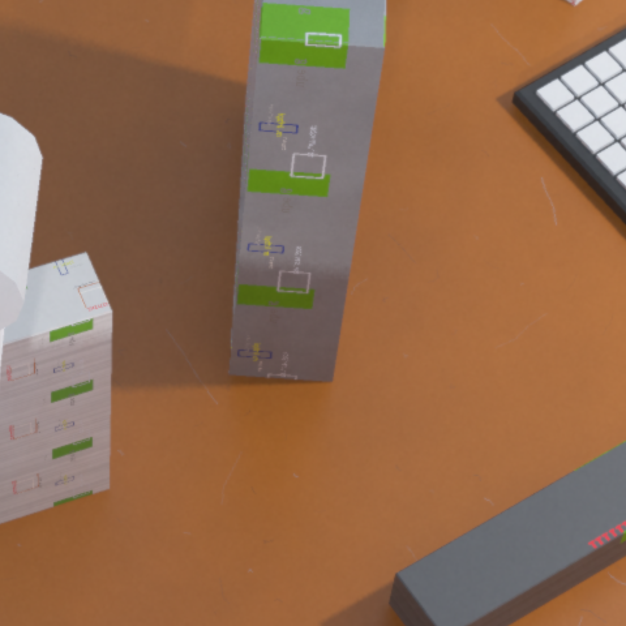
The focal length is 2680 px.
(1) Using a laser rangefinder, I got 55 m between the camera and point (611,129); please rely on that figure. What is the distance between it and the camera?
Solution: About 1.63 m, going by the photo. Is 55 m a typo?
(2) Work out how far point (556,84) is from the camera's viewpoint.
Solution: 1.64 m
